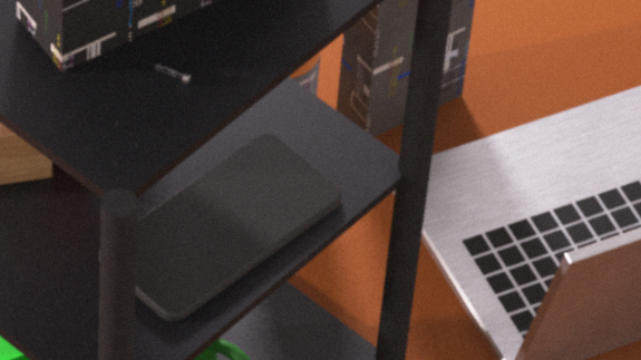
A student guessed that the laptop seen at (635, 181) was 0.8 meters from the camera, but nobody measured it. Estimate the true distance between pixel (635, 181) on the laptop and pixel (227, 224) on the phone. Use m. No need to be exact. The distance is about 0.4 meters.
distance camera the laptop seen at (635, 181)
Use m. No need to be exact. 2.6 meters or so.
